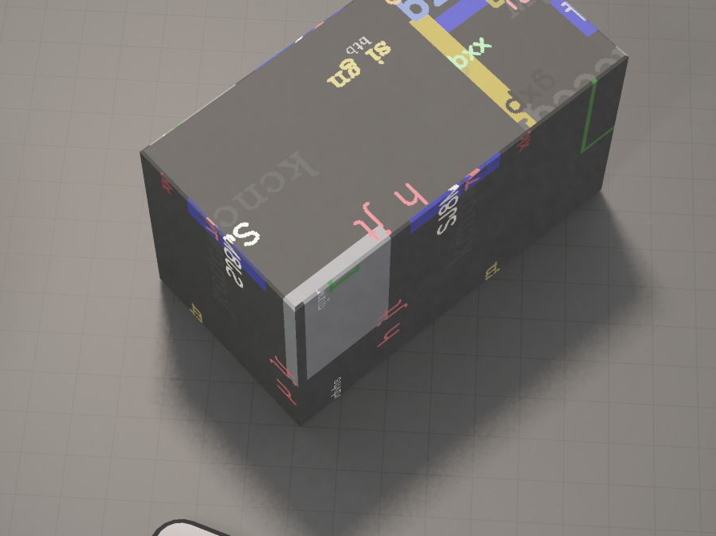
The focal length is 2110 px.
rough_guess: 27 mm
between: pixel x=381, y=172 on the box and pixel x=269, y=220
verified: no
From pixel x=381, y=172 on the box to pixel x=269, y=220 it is 34 mm.
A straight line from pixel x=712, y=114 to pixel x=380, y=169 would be 148 mm long.
